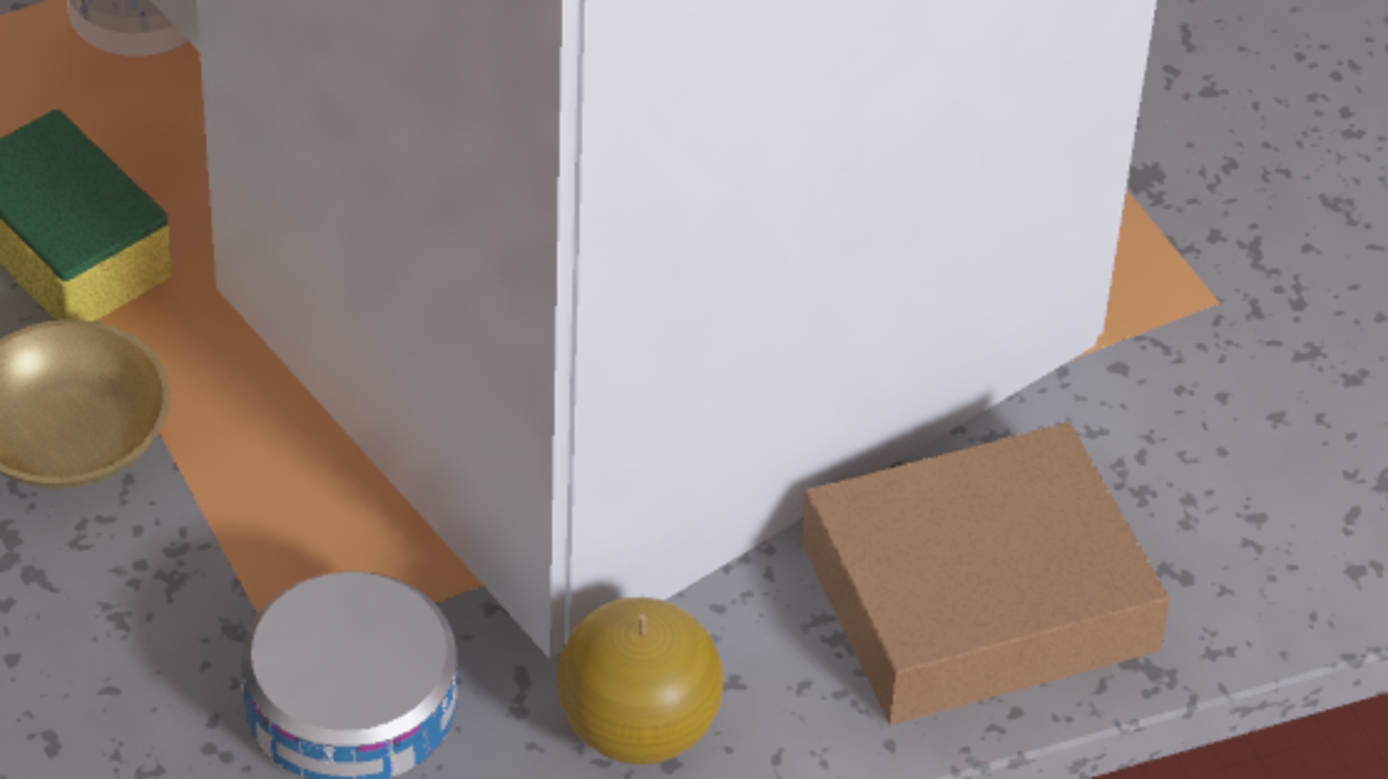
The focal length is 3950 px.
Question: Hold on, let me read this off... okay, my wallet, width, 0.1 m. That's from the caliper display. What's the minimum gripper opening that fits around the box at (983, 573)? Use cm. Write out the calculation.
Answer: Depth ≈ 160.0 cm
Edges: (833, 611), (1131, 529)
Apparent size = √((1131 - 833)² + (611 - 529)²) = 309 px
Physical size = depth × apparent size / focal length = 160.0 × 309 / 3950 = 12.5 cm
